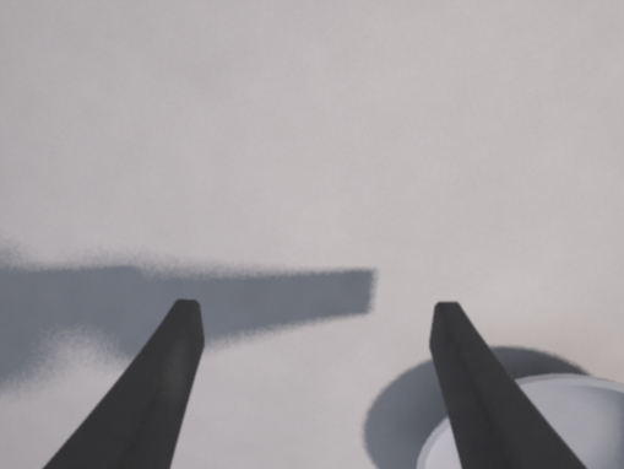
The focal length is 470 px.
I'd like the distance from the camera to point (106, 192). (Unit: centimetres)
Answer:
approximately 13.6 cm
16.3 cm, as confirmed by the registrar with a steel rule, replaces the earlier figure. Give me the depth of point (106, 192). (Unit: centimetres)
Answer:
16.3 cm
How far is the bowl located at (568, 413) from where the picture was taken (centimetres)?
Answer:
approximately 20.1 cm
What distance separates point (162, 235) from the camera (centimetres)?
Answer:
approximately 17.1 cm
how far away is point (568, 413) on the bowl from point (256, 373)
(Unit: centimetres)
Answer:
approximately 13.4 cm
